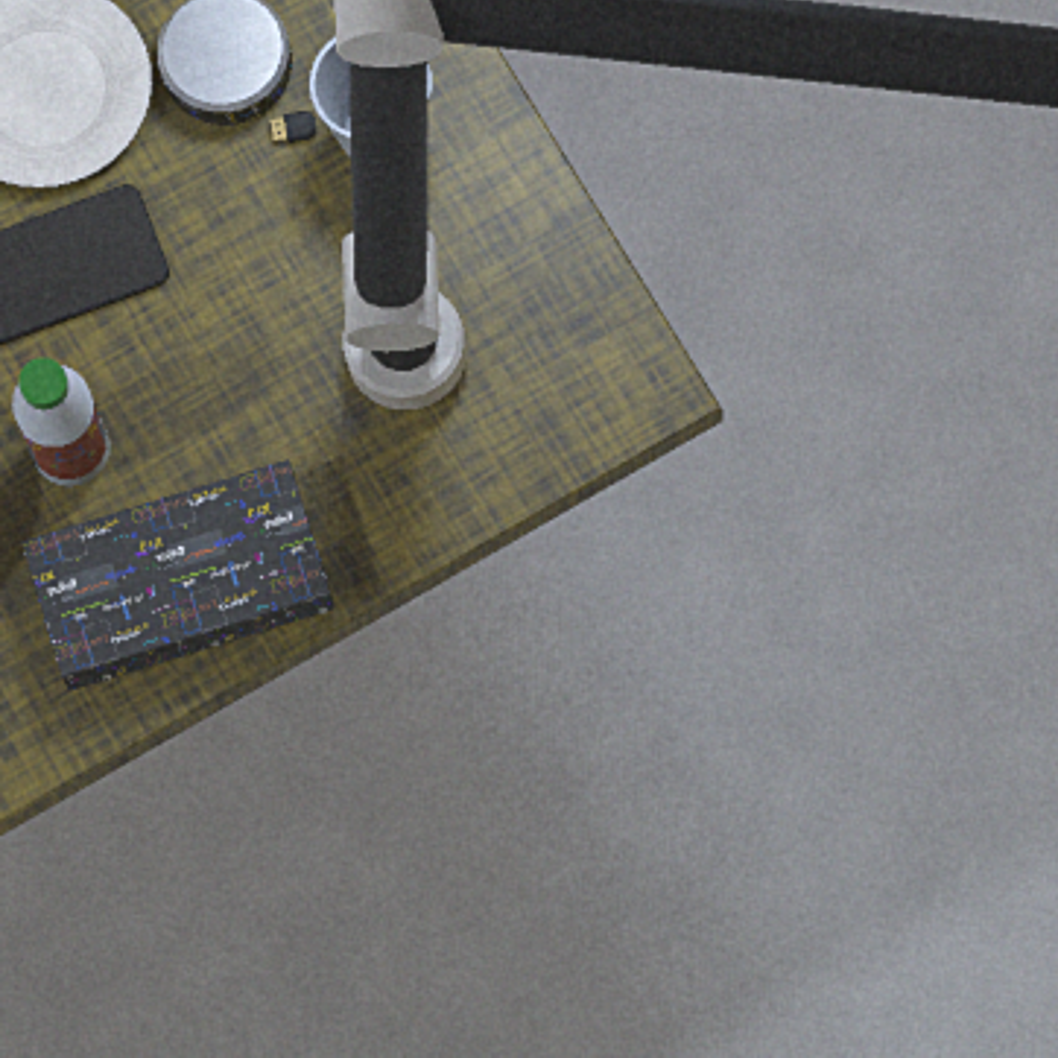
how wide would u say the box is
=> 0.1 metres
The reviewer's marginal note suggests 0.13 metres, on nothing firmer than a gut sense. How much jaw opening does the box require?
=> 0.1 metres
